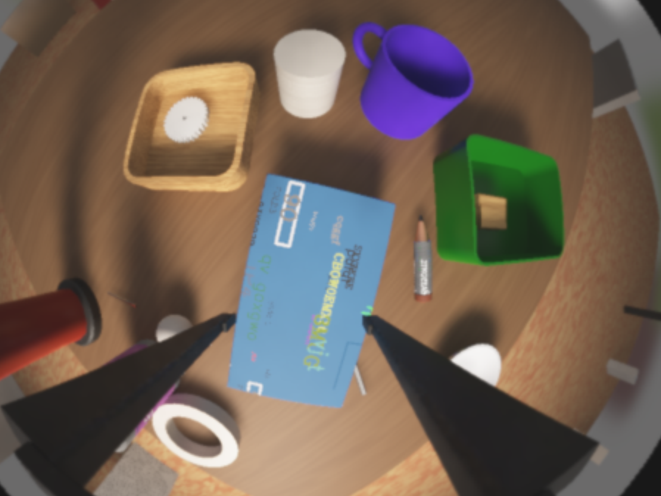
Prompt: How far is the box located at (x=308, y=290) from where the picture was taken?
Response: 0.19 m

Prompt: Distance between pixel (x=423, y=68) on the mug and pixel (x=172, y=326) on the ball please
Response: 0.359 m

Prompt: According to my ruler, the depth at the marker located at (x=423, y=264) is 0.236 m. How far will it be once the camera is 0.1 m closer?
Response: 0.136 m

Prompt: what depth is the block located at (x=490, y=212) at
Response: 0.229 m

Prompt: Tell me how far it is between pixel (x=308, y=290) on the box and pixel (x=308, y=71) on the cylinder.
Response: 0.178 m

